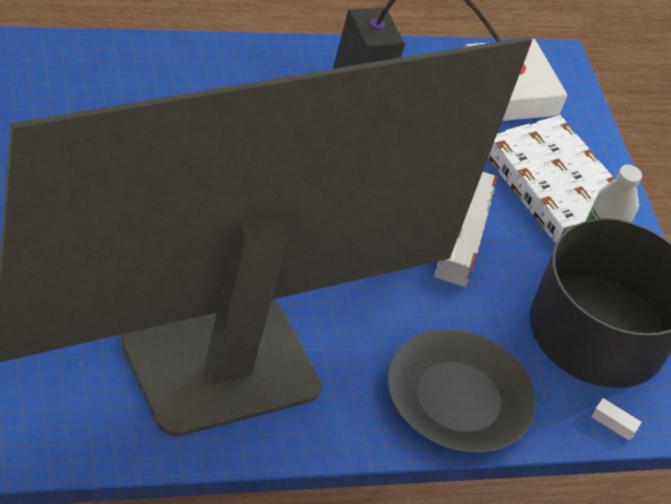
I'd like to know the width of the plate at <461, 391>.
0.19 metres
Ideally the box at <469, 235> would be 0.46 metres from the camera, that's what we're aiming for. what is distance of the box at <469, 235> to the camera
2.23 metres
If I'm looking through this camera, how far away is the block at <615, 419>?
2.09 metres
